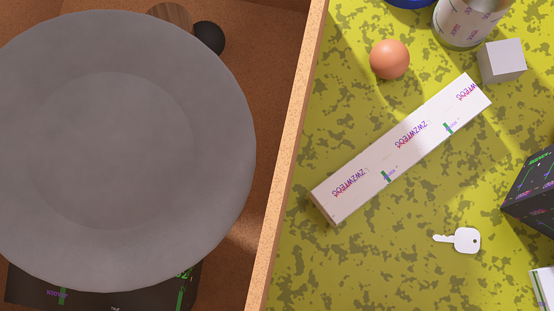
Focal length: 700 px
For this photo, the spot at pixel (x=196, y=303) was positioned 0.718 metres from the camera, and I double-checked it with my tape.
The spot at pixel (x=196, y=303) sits 0.718 metres from the camera.
